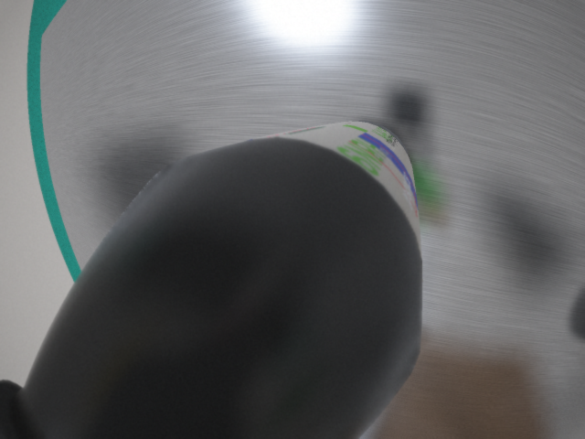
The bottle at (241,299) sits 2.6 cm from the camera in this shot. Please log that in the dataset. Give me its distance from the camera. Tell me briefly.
Depth: 2.6 cm.
